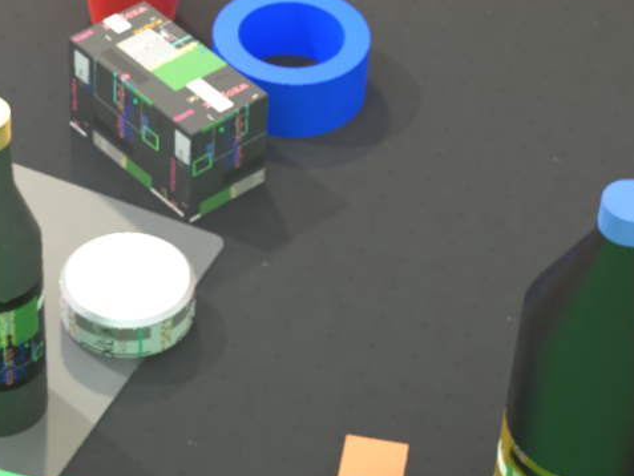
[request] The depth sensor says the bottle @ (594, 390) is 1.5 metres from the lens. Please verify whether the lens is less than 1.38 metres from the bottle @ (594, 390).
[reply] No.
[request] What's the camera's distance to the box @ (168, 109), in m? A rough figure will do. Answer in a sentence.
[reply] Along the camera's viewing axis, the box @ (168, 109) is 1.99 metres out.
